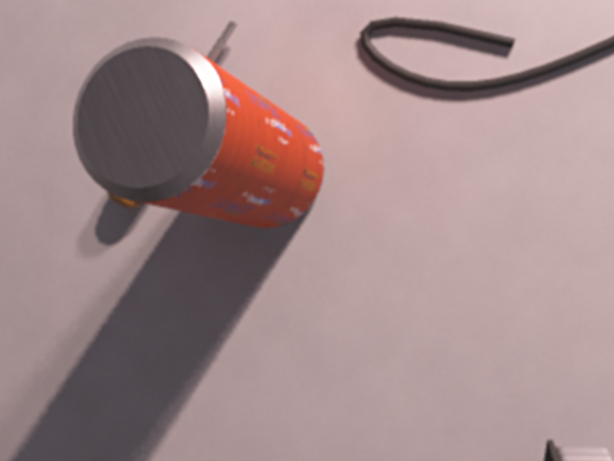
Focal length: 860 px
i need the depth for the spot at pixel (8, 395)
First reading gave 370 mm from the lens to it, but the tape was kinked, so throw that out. 426 mm.
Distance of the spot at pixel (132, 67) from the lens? About 271 mm from the camera.
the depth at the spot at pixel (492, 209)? It's roughly 370 mm from the lens.
